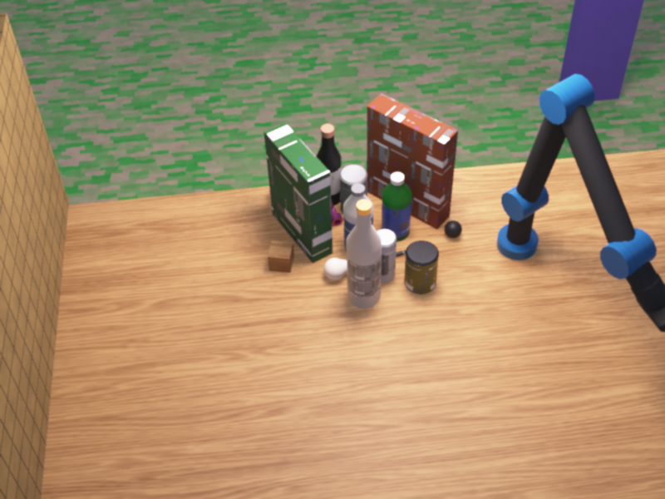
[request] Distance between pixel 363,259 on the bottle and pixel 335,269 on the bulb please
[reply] Looks like 0.16 m.
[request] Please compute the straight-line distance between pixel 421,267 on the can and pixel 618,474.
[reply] Roughly 0.59 m.
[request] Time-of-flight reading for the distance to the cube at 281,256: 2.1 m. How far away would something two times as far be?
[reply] It works out to 4.2 m.
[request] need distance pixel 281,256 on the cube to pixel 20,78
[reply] Straight line: 0.64 m.
